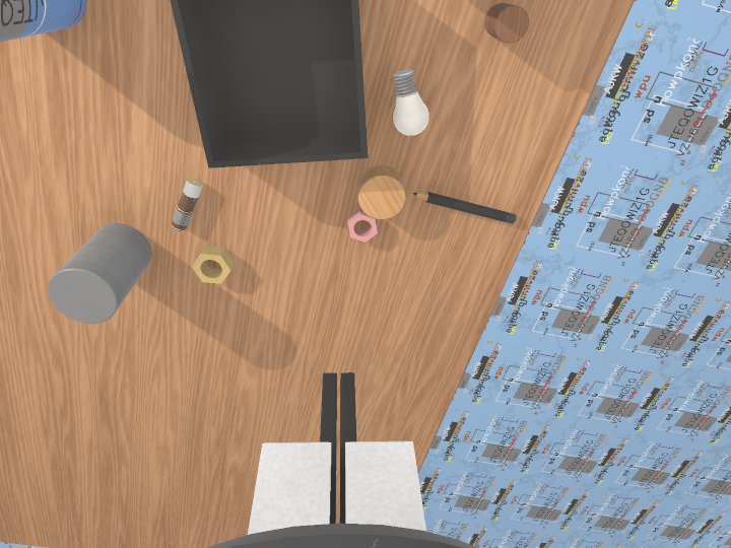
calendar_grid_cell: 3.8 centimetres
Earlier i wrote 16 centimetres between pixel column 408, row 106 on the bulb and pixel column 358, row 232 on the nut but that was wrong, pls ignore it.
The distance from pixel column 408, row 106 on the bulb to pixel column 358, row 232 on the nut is 12.8 centimetres.
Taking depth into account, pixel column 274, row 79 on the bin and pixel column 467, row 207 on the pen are 20.1 centimetres apart.
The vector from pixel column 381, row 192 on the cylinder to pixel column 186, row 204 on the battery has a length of 17.5 centimetres.
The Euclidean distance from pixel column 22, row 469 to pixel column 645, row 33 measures 132.3 centimetres.
